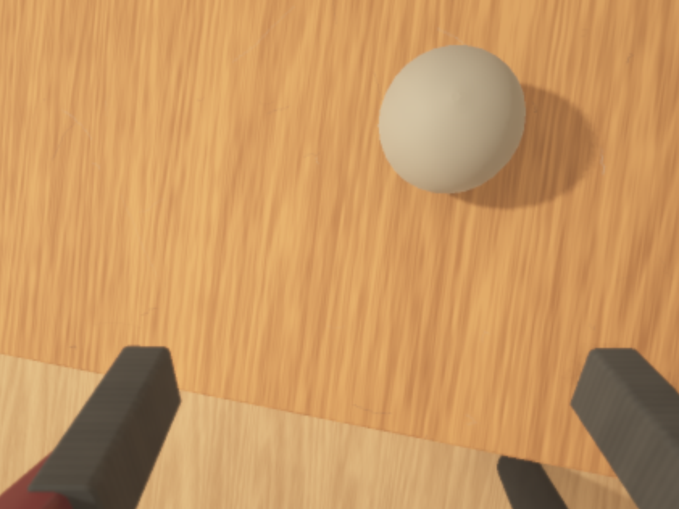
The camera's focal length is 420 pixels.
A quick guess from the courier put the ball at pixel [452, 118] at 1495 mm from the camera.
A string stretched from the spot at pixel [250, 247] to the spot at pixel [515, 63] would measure 180 mm.
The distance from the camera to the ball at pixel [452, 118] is 173 mm.
